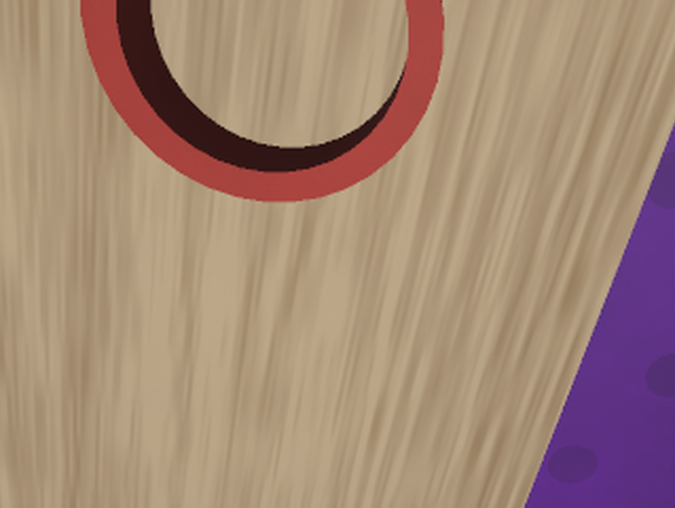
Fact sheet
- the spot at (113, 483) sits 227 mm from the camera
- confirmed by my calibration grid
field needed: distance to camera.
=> 227 mm
